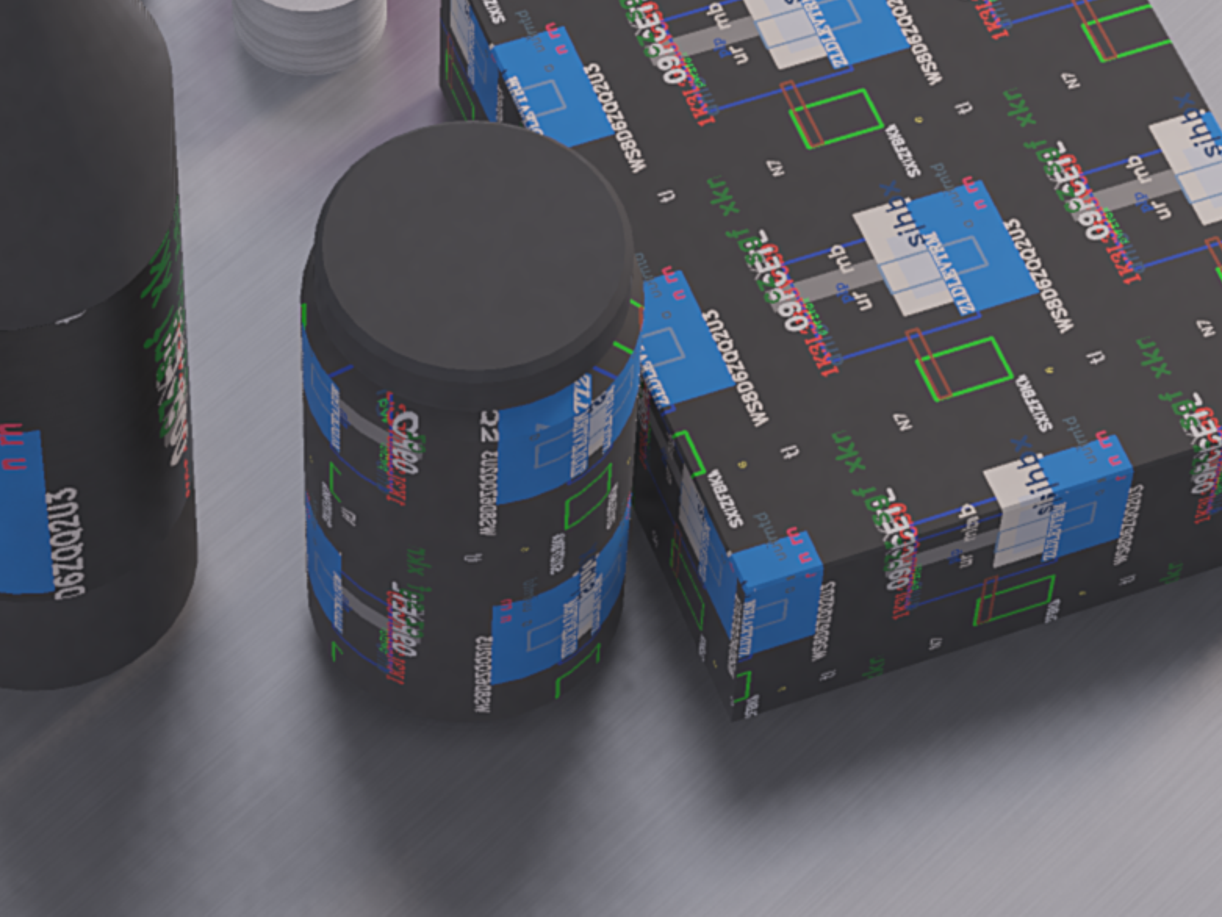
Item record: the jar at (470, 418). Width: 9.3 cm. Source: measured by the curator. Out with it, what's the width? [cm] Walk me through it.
True size ≈ 9.3 cm (from the question)
There's nothing to calculate: the width is 9.3 cm.
